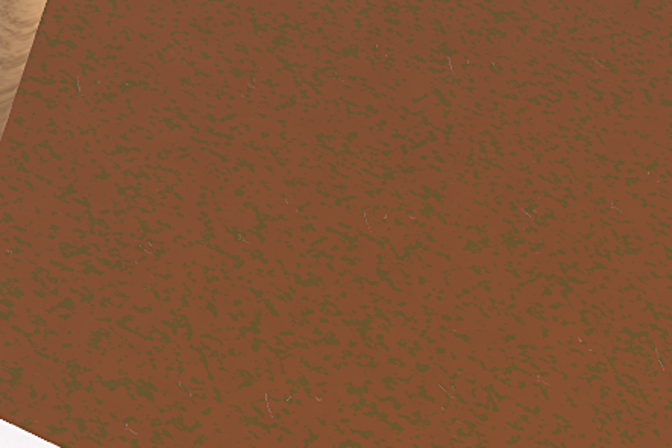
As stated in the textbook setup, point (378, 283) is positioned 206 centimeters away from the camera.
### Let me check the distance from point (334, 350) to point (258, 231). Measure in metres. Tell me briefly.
Straight line: 0.11m.

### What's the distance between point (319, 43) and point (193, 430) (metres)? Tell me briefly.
0.44m

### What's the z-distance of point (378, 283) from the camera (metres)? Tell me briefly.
Using the given value, 2.06m.

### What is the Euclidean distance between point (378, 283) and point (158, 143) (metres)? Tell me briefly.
0.18m

